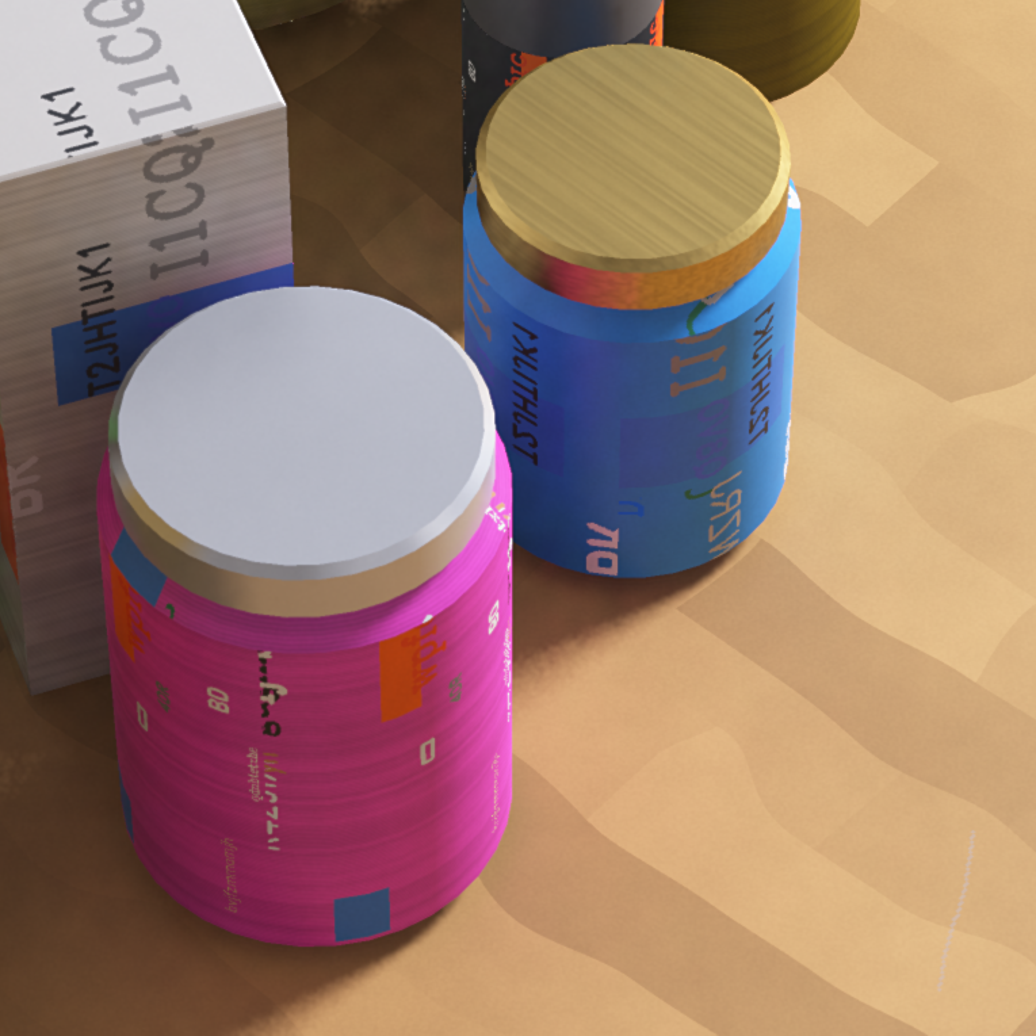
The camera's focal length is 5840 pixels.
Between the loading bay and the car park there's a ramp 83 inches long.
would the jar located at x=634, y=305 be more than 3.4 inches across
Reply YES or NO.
NO
